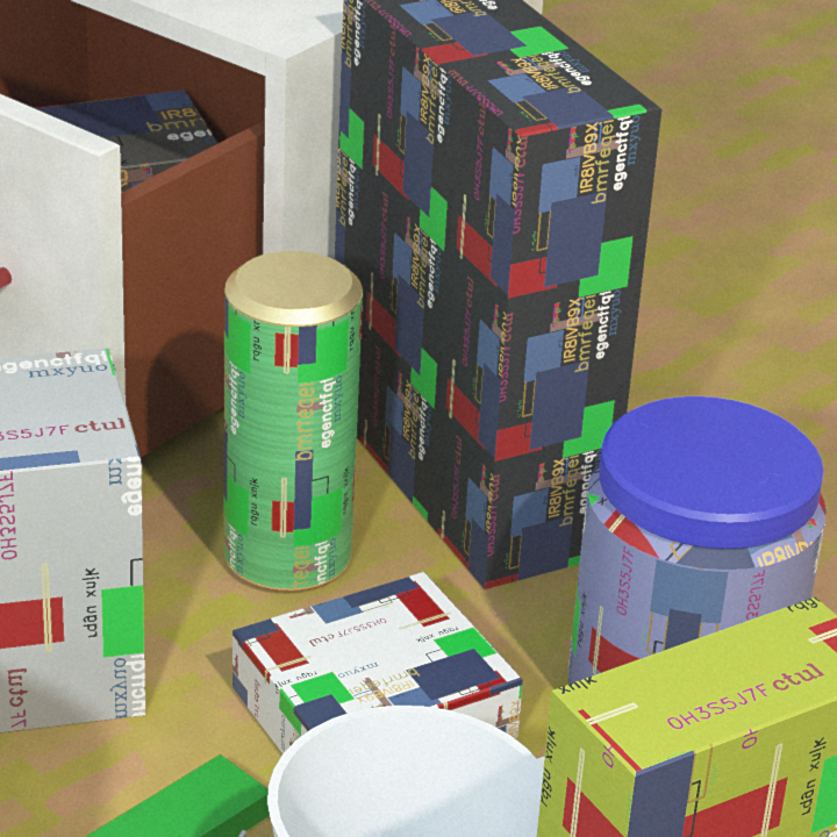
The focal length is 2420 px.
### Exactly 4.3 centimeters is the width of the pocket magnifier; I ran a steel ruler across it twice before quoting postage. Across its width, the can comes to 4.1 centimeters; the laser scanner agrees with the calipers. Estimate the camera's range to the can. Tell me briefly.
Depth: 74.3 centimeters.

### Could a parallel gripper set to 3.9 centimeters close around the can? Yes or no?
No

